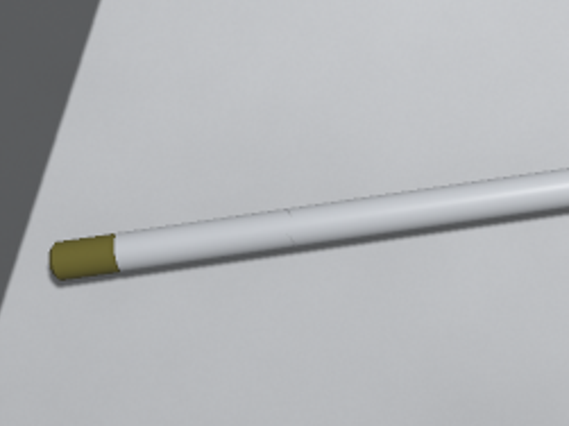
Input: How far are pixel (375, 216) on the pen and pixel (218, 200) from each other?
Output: about 3.1 cm
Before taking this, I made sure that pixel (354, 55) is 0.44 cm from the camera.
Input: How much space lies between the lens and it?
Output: It looks closer to 18.2 cm, so I'd double-check that 0.44 cm.
